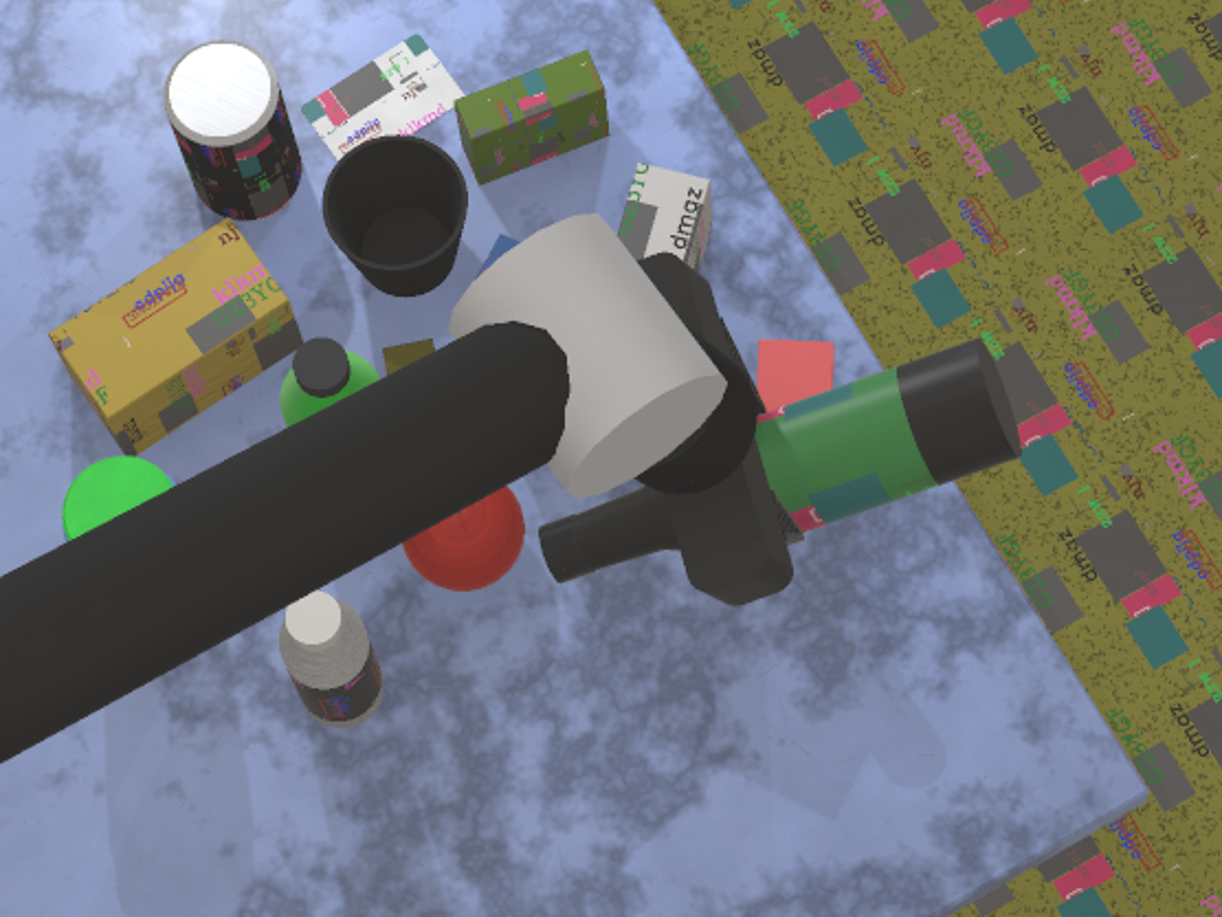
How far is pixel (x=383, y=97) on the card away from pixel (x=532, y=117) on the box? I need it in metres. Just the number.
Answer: 0.12
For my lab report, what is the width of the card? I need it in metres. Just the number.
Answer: 0.05
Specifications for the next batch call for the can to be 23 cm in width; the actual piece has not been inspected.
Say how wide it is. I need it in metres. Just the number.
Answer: 0.06
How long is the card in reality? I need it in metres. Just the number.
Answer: 0.08
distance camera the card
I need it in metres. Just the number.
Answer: 2.23
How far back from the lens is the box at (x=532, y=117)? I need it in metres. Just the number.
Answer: 2.15
